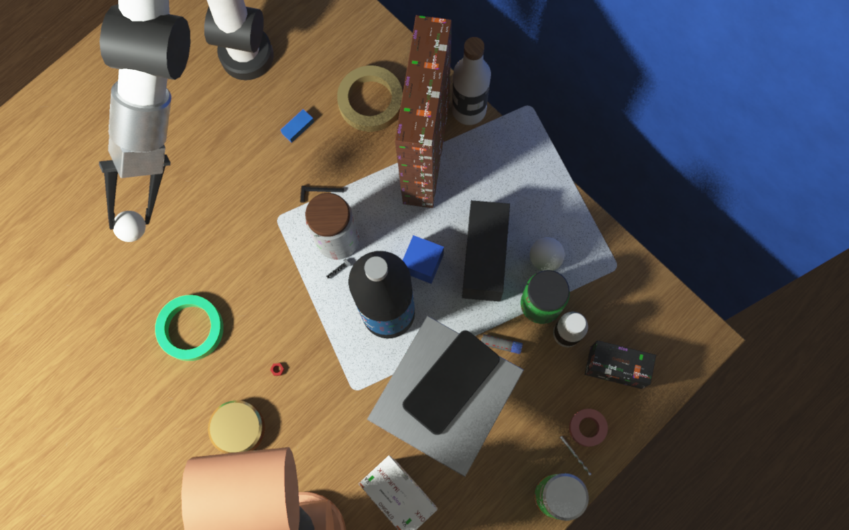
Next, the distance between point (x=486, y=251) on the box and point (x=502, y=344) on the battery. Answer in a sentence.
That's roughly 0.5 feet.
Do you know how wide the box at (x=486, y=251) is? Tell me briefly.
Roughly 0.2 feet.
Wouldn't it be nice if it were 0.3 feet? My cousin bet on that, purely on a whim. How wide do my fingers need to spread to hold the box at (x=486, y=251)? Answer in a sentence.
It measures about 0.2 feet.
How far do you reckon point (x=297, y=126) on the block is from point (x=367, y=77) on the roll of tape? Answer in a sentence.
They're about 0.5 feet apart.
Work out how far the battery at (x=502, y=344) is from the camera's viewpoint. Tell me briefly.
Depth: 4.8 feet.
